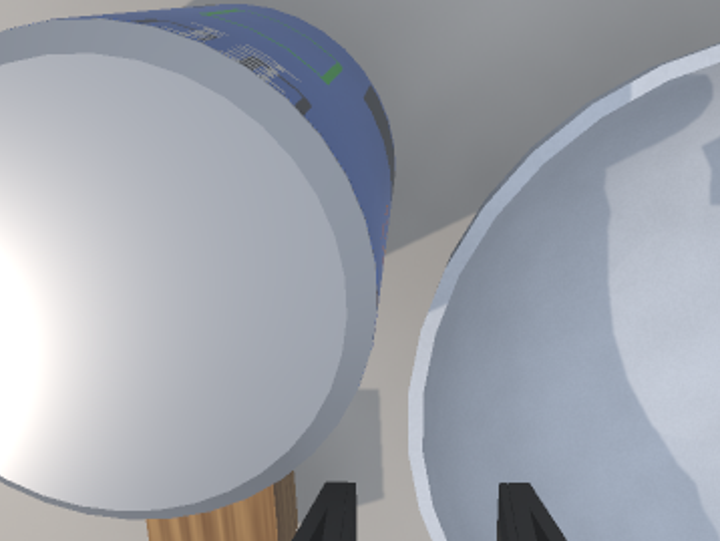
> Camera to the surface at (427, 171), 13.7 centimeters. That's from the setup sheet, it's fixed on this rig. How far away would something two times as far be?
27.4 centimeters.
